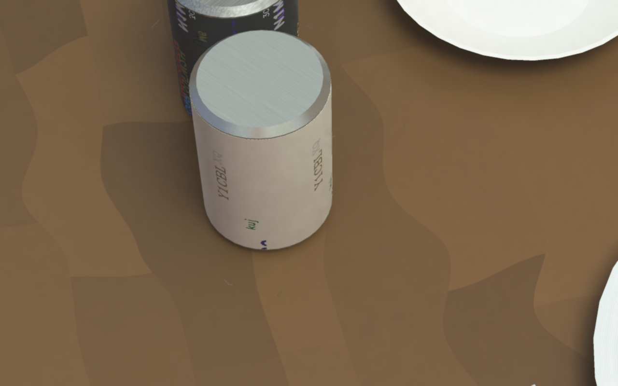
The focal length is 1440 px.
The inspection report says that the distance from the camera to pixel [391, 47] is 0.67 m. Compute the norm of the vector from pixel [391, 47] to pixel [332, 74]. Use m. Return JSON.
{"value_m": 0.03}

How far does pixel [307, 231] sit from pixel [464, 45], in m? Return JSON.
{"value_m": 0.12}

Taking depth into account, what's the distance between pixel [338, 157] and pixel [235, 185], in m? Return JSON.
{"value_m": 0.08}

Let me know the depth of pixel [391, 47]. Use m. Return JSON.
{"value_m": 0.67}

